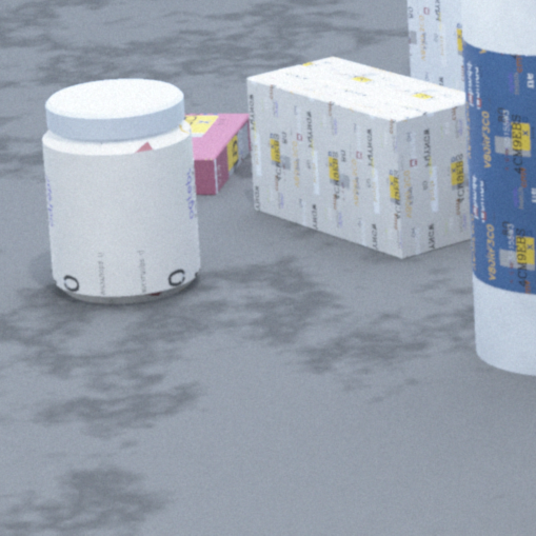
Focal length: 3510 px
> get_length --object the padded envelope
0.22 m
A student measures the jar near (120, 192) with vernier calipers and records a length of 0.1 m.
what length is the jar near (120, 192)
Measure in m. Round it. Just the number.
0.1

